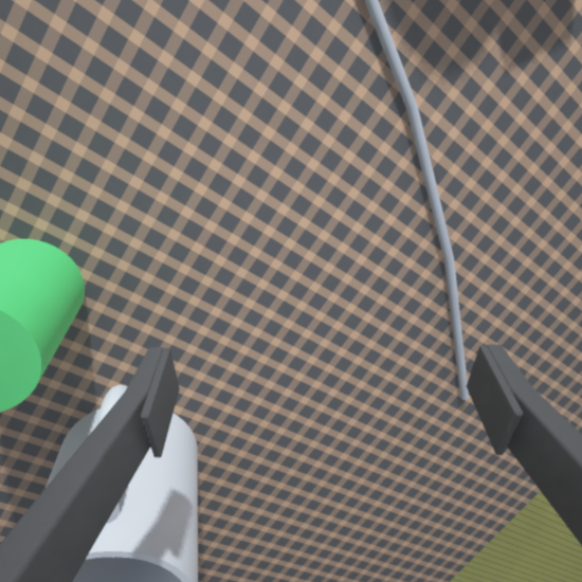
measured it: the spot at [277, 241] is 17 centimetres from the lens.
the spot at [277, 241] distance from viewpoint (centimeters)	17
